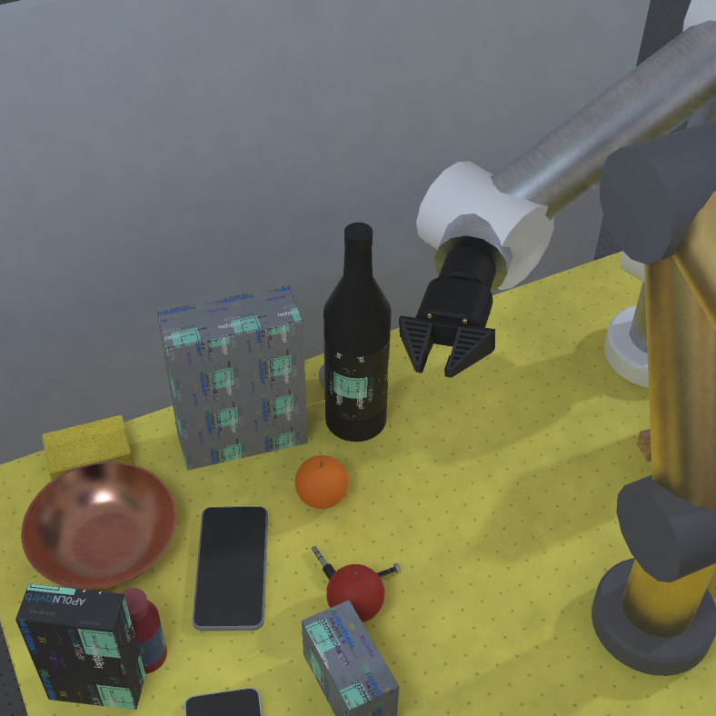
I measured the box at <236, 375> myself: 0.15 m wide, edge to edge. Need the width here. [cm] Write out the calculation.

Physical size ≈ 15.0 cm (your figure)
There's nothing to calculate: the width is 15.0 cm.
